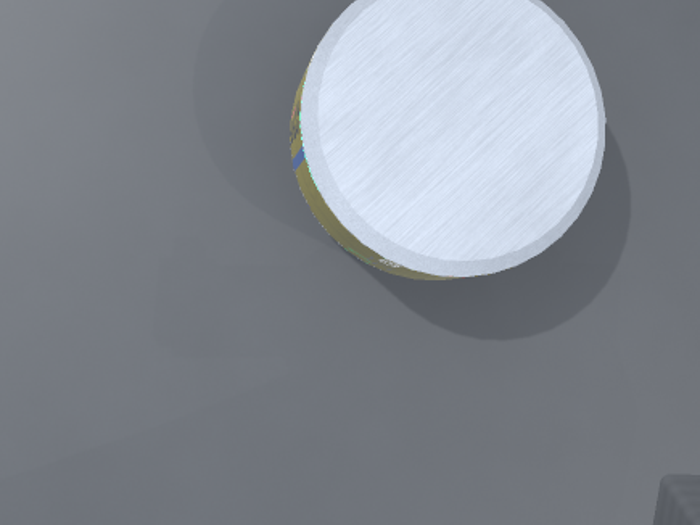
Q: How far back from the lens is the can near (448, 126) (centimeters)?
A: 24.5cm
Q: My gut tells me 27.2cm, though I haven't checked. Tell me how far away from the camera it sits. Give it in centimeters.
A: 24.5cm
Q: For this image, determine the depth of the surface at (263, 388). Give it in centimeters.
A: 26.8cm
